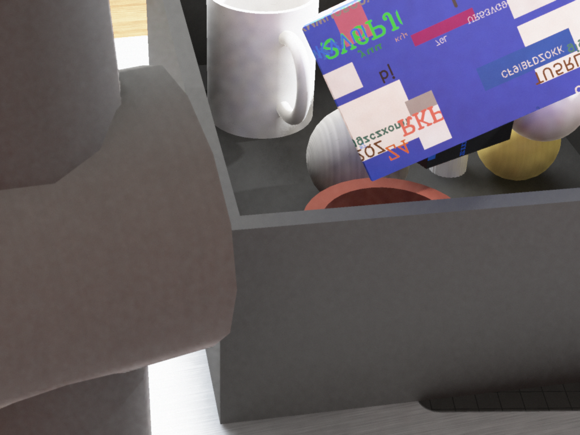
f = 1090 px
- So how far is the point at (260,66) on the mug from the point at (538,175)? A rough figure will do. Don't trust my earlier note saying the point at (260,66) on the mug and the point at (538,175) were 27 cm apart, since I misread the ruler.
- 21 cm
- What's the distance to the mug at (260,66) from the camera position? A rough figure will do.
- 74 cm
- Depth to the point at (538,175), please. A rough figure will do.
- 75 cm
